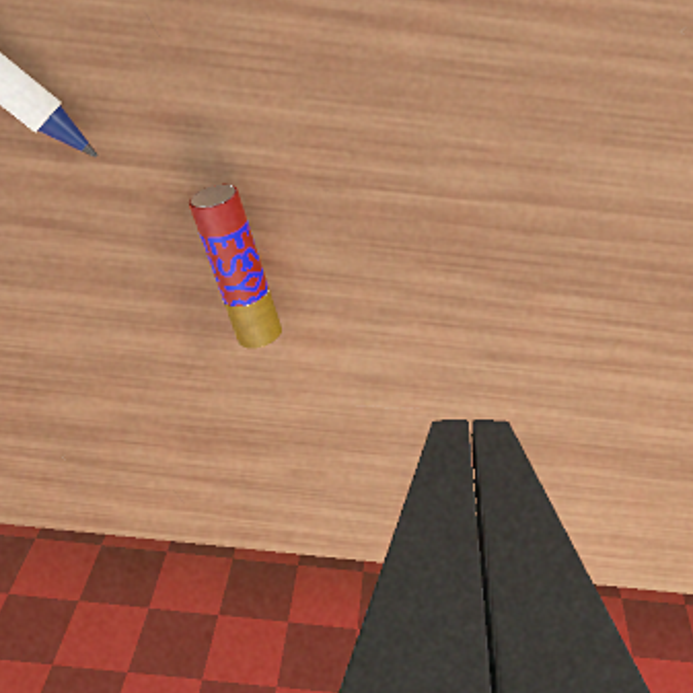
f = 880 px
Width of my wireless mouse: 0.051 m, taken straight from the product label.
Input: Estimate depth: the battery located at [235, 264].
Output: About 0.257 m.
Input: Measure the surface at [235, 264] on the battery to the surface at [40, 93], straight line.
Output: About 0.069 m.
